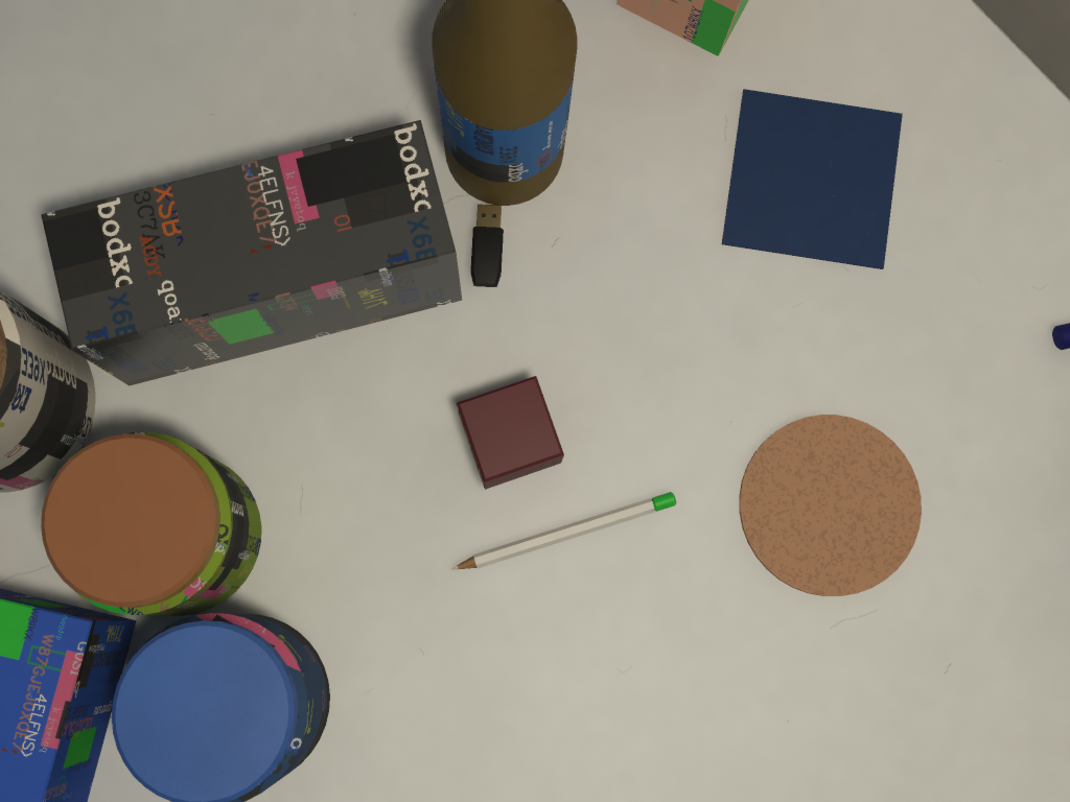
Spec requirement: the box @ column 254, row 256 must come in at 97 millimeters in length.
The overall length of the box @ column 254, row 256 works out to 168 millimeters.
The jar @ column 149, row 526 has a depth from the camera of 604 millimeters.
